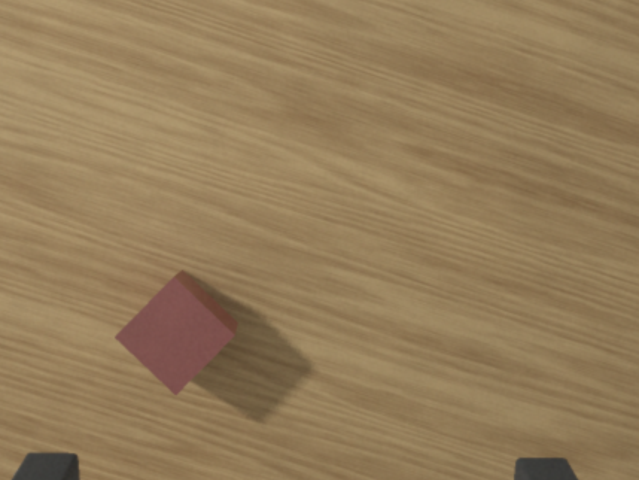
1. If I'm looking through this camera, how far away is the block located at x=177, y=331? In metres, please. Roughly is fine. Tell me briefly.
0.32 m.
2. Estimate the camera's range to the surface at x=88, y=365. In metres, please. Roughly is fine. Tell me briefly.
About 0.36 m.
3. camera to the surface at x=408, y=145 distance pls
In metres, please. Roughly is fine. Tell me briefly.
Looks like 0.36 m.
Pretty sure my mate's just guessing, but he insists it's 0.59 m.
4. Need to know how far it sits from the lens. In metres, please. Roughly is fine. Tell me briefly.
Maybe 0.36 m.
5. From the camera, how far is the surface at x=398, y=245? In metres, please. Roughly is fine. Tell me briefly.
0.36 m, roughly.
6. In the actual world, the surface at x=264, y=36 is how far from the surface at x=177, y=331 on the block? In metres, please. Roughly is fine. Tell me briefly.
About 0.13 m.
